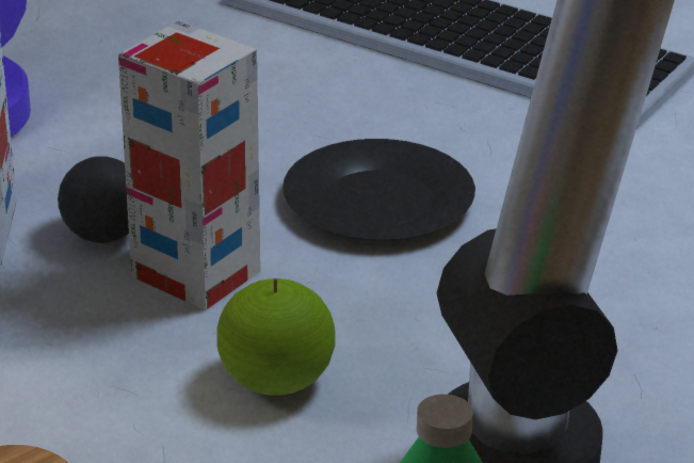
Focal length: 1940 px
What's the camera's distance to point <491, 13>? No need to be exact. Approximately 1.8 metres.
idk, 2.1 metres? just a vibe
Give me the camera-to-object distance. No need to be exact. About 1.8 metres.
